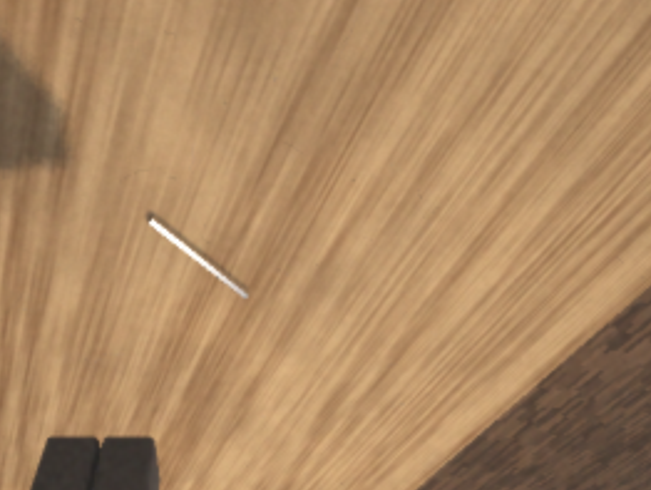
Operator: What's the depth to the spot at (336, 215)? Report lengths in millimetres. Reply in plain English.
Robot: The distance between the lens and the spot at (336, 215) is 221 mm.
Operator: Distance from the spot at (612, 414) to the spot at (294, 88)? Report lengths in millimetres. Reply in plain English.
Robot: Measured in 3D, the distance from the spot at (294, 88) to the spot at (612, 414) is 2688 mm.
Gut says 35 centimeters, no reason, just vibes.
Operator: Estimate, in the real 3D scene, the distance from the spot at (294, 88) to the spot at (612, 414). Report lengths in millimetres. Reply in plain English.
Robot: The spot at (294, 88) and the spot at (612, 414) are 2688 mm apart.
